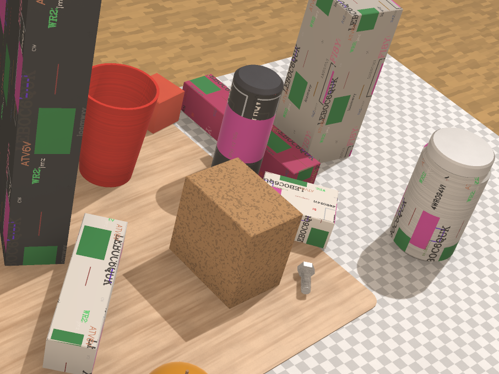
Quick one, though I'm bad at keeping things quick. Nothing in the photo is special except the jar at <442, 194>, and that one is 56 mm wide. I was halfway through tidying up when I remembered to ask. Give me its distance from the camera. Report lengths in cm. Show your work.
Actual size ≈ 5.6 cm, as given
Edges: (410, 179), (473, 209)
Size in the image = √((473 − 410)² + (209 − 179)²) = 70 px
Focal length ≈ 1000 px
Distance from the camera = focal length × actual size ÷ size in the image = 1000 × 5.6 ÷ 70 = 80.0 cm
